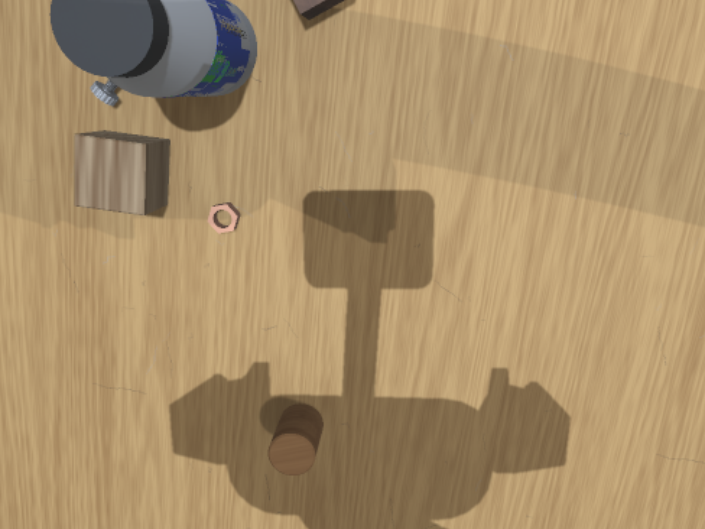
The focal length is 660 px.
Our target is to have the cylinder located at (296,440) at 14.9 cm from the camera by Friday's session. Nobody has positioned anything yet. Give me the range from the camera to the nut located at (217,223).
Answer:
31.7 cm
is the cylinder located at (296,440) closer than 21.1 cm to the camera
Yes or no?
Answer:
No
